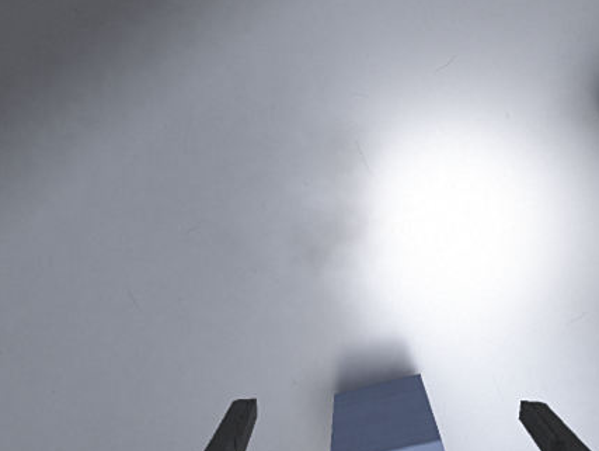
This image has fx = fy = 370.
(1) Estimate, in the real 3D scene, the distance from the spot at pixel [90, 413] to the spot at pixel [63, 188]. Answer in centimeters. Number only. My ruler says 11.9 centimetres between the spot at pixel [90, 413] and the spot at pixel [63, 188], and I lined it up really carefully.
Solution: 11.9
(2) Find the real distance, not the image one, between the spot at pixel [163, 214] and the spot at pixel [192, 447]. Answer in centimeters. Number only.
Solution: 12.7
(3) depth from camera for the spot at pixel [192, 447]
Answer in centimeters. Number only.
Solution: 19.9
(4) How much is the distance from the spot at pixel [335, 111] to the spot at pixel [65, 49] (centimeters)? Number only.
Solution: 11.8
